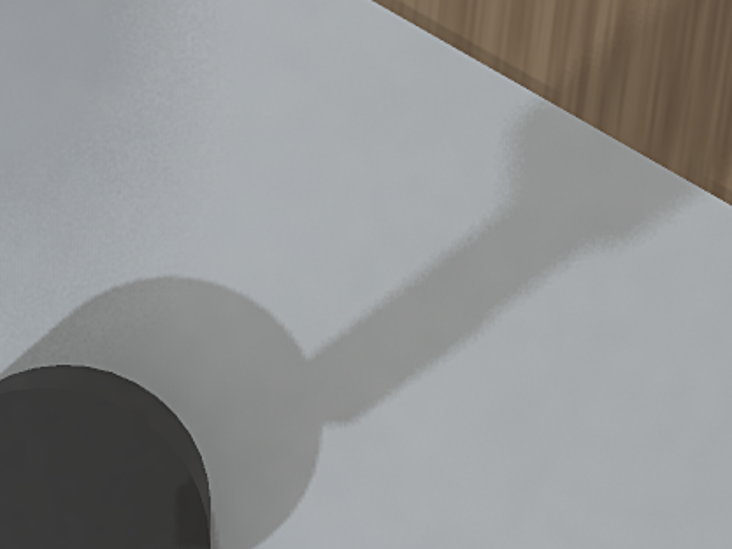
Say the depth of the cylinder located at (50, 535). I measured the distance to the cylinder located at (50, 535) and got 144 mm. 144 mm.
